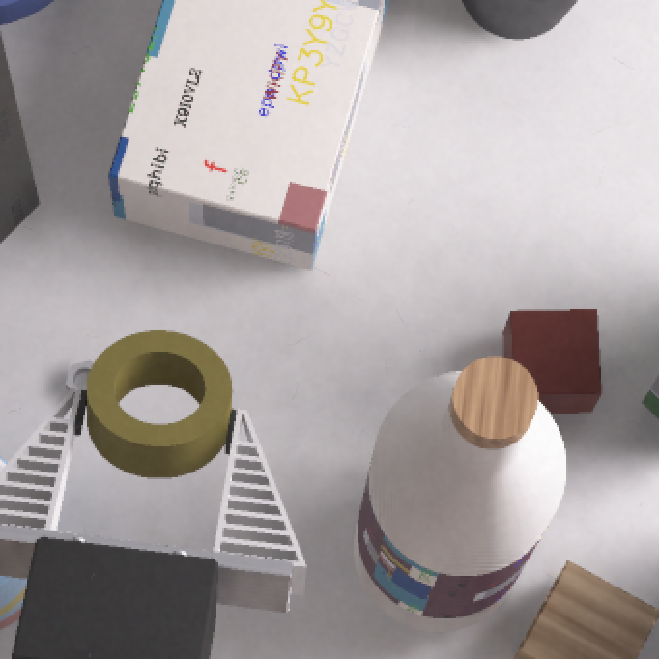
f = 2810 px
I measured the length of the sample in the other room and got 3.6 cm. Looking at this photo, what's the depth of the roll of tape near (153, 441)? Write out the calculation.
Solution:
Actual span ≈ 5.0 cm
Endpoints: (87, 404), (230, 404)
Span in pixels = 230 - 87 = 143 px
Depth = focal length · actual span / span in pixels = 2810 · 5.0 / 143 = 98.3 cm
